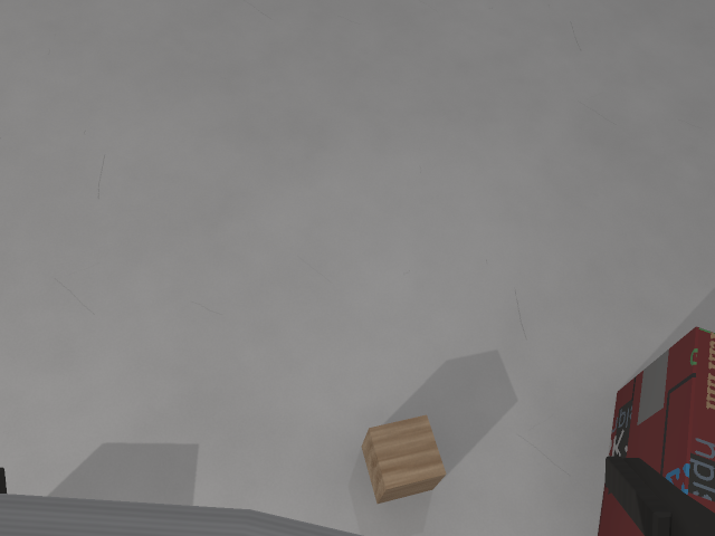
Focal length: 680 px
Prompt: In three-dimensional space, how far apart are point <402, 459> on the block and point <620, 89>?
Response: ~11.2 inches

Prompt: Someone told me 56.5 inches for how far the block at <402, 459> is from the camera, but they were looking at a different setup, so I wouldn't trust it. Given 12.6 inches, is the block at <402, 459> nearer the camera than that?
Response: yes

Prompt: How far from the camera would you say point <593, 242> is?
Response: ~13.9 inches

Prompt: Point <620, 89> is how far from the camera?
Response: ~16.5 inches

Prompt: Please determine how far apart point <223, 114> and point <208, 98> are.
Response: ~0.6 inches

